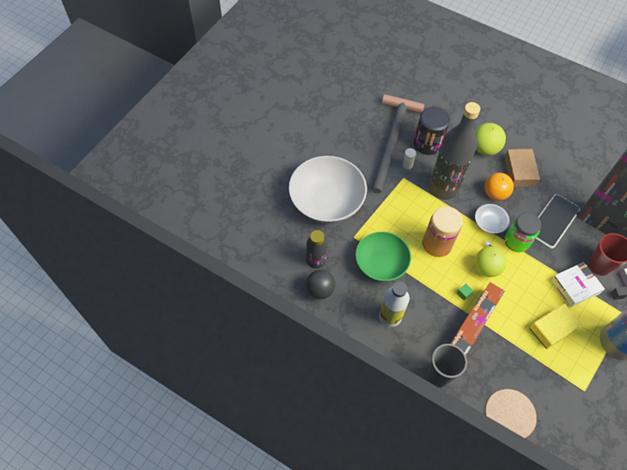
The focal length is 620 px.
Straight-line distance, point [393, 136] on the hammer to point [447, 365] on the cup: 2 ft.
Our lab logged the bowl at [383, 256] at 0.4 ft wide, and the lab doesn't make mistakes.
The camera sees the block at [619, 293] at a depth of 4.4 ft.
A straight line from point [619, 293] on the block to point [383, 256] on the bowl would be 1.7 ft long.
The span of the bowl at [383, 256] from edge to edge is 0.4 ft.
